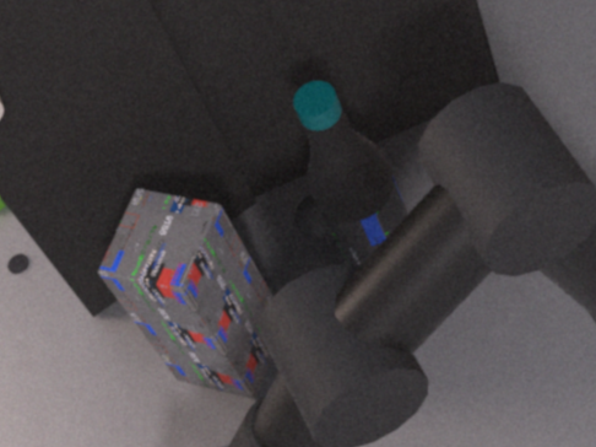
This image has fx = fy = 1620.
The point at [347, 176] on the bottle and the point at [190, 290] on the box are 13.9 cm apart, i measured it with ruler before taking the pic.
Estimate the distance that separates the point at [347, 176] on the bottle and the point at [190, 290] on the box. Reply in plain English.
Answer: It comes to 13.9 cm.
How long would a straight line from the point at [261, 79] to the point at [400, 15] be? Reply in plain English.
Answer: 11.8 cm
